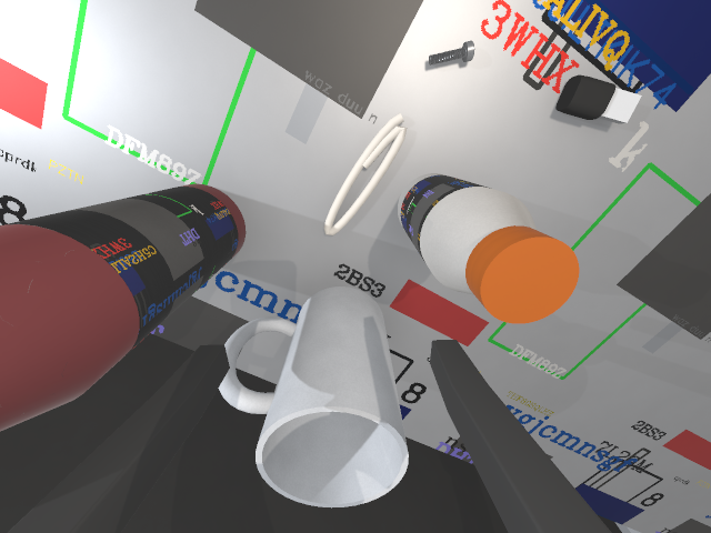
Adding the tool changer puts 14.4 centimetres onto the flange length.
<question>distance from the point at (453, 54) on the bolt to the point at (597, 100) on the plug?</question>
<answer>8.7 centimetres.</answer>
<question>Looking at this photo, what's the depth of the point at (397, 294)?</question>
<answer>22.7 centimetres.</answer>
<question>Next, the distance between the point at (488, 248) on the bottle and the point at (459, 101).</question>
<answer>13 centimetres.</answer>
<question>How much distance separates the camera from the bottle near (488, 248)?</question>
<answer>9 centimetres.</answer>
